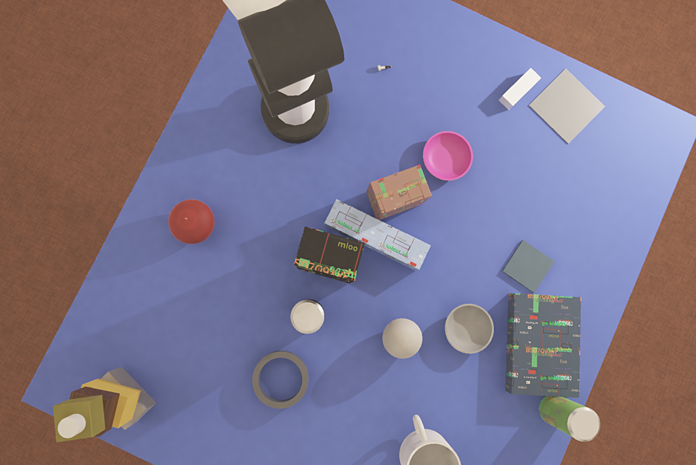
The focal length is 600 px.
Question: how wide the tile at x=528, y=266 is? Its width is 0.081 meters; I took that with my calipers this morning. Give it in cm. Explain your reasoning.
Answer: True size = 8.1 cm (from the question)
Answer: 8.1 cm
